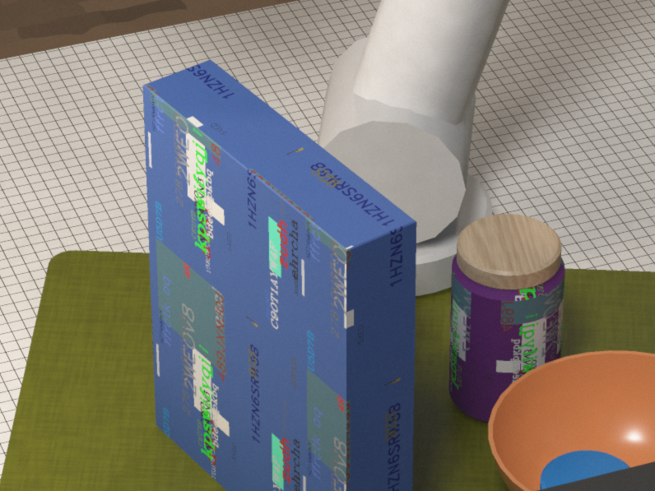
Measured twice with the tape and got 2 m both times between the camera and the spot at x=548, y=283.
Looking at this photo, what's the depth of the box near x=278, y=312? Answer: The camera is separated from the box near x=278, y=312 by 1.87 m.
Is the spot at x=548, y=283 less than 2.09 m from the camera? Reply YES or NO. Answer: YES.
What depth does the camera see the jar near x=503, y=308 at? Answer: The camera is separated from the jar near x=503, y=308 by 1.99 m.
